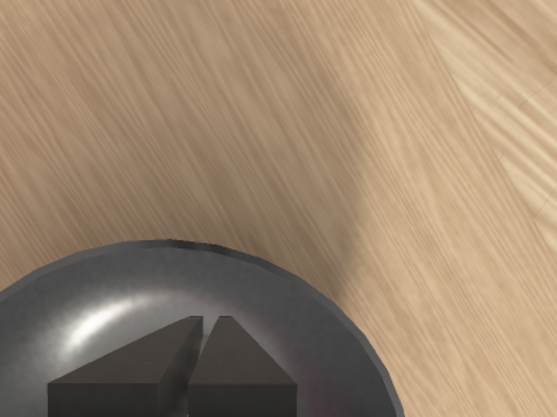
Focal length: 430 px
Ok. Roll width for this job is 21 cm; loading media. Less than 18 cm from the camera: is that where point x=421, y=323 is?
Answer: Nope.
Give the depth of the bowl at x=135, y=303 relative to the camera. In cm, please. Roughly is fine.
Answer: It's 20 cm away.
